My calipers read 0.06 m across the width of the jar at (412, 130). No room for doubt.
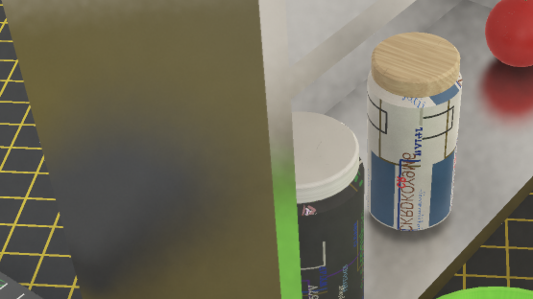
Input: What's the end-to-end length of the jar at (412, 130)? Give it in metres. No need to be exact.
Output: 0.14 m.
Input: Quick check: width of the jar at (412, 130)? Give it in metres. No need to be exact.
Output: 0.06 m.
